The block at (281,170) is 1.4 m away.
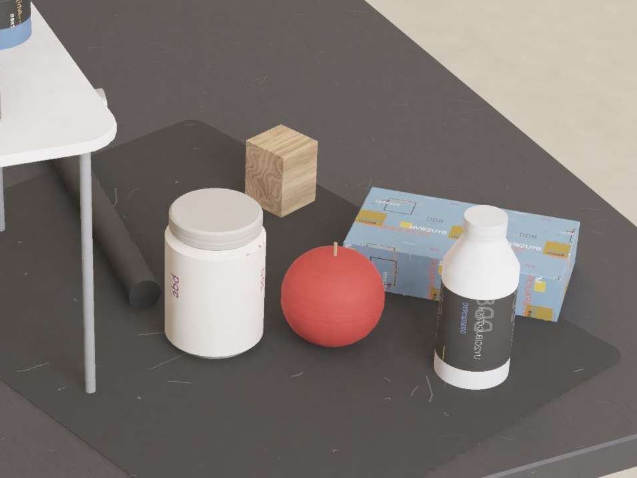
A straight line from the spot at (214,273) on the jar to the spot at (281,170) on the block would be 0.2 m long.
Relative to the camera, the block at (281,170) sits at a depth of 1.4 m.
